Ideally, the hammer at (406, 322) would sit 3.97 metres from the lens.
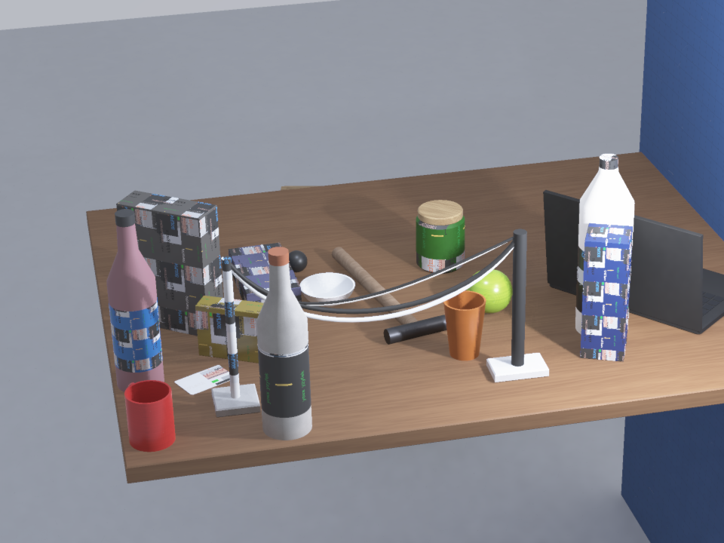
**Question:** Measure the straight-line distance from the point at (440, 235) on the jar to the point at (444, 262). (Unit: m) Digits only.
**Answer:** 0.05

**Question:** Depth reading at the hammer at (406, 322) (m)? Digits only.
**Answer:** 2.87

